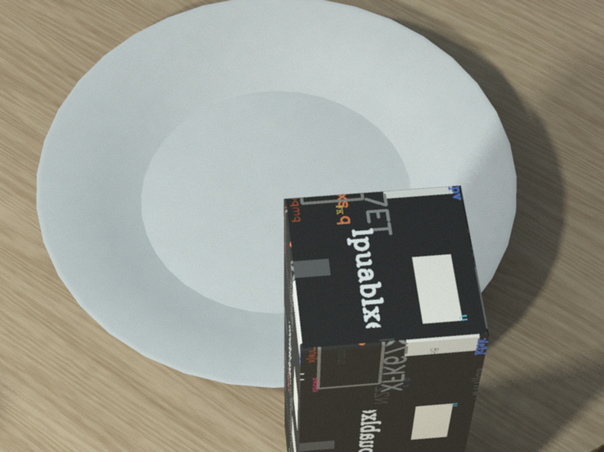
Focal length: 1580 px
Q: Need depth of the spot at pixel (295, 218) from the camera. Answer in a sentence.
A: It's 0.62 meters away.
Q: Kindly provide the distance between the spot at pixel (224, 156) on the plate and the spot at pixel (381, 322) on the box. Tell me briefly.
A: Somewhere around 0.306 meters.
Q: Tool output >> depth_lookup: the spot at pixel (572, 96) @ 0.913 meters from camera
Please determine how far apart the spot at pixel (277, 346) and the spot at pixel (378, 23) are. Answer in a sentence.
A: I get 0.216 meters.
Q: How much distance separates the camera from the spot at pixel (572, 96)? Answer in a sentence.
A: The depth is 0.913 meters.
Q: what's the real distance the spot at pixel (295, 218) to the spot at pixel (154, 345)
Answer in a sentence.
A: It comes to 0.198 meters.
